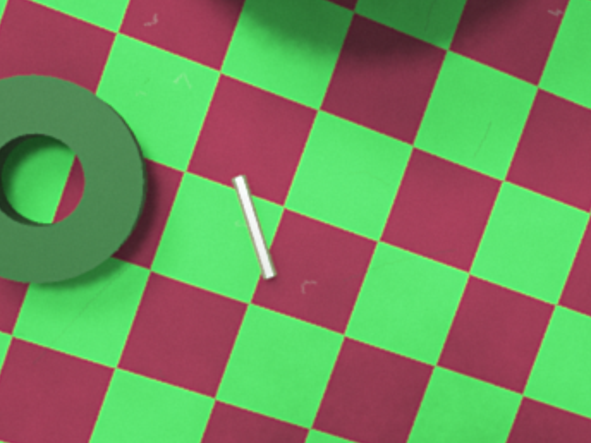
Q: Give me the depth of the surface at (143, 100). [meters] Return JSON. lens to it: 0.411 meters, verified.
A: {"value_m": 0.411}
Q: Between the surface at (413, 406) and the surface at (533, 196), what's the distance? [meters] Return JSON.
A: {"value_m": 0.127}
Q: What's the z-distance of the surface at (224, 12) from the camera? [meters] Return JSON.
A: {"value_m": 0.412}
